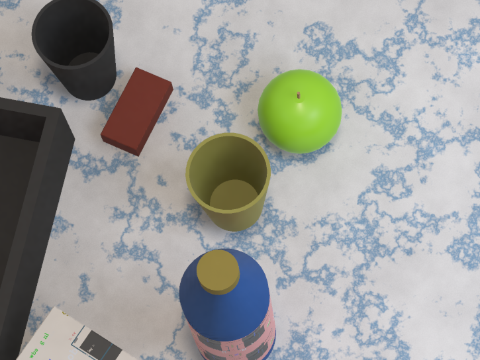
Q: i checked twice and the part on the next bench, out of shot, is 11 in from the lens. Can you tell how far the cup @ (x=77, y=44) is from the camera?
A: 54.8 in.
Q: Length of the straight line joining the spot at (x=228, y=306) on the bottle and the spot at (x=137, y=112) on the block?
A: 10.8 in.
